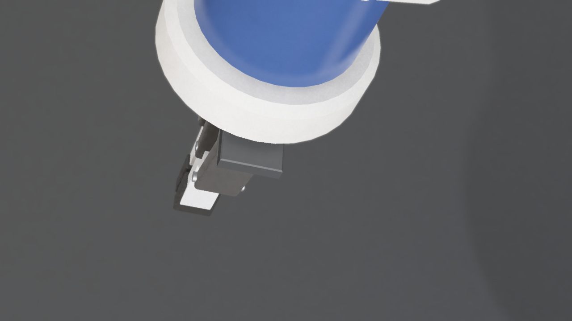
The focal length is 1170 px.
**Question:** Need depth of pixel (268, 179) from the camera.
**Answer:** 928 mm

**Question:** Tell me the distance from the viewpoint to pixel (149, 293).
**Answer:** 881 mm

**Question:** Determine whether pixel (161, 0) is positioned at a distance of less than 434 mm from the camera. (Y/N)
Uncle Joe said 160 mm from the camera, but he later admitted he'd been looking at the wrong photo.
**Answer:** N

